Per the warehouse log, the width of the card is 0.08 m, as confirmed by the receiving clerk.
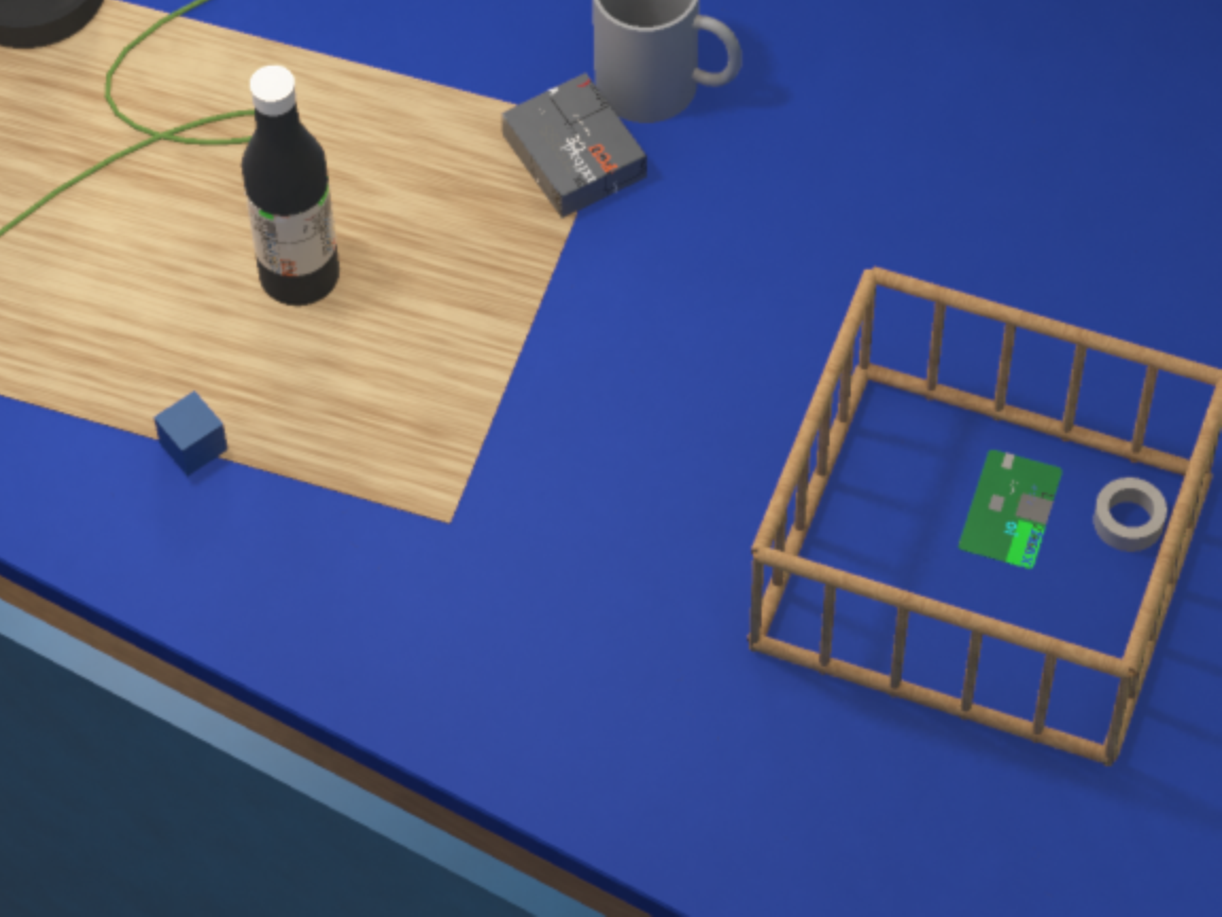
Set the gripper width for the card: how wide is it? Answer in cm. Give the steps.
Physical size ≈ 8.0 cm (your figure)
So the width is 8.0 cm.
